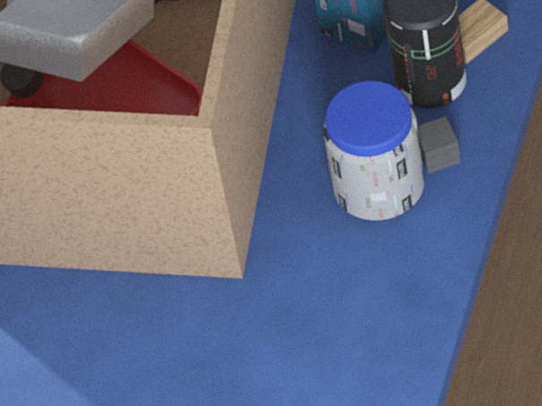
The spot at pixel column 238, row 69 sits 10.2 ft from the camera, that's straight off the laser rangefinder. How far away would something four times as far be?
40.8 ft
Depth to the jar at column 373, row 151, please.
10.2 ft
